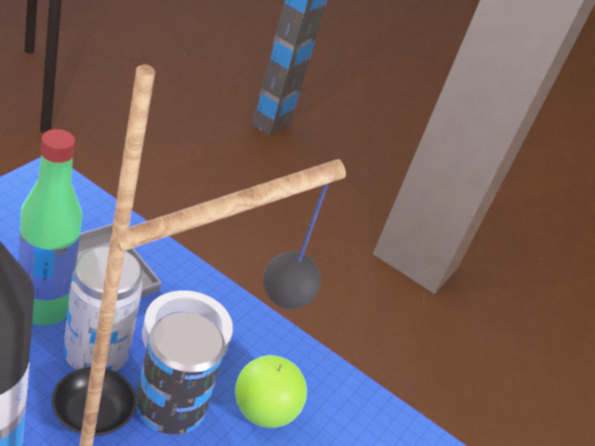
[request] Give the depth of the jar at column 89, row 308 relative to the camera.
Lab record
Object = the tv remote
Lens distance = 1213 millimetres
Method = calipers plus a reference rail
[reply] It's about 830 millimetres away.
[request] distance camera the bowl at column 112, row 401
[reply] Approximately 877 millimetres.
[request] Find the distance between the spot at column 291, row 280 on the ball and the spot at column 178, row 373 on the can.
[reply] They're about 216 millimetres apart.
